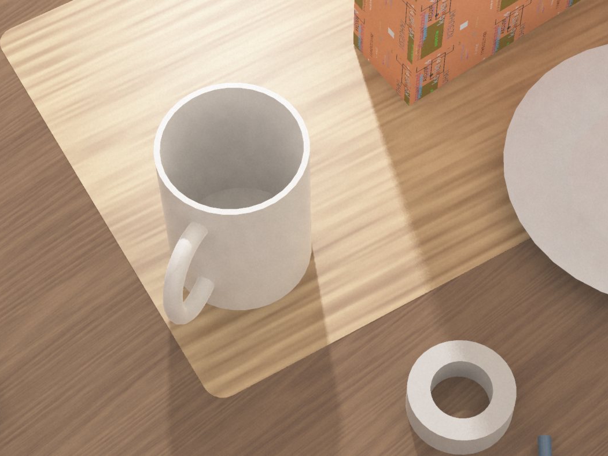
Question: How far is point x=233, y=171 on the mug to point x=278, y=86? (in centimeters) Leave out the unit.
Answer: 7.8

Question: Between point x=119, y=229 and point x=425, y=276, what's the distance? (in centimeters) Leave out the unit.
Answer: 17

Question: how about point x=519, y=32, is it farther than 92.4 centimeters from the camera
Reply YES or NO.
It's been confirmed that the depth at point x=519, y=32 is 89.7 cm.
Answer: NO

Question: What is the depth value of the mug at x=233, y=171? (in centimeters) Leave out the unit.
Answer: 84

